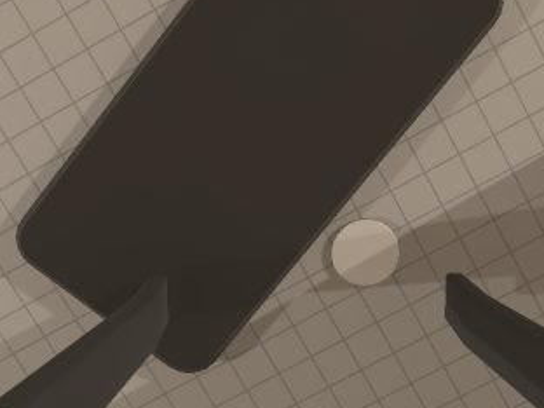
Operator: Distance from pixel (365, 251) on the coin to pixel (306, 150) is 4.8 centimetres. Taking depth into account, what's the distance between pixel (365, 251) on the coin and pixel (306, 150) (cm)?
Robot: 4.8
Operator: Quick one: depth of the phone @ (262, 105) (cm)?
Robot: 19.8
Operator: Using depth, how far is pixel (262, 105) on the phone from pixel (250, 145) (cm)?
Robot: 1.5
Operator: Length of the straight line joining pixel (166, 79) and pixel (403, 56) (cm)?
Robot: 8.6
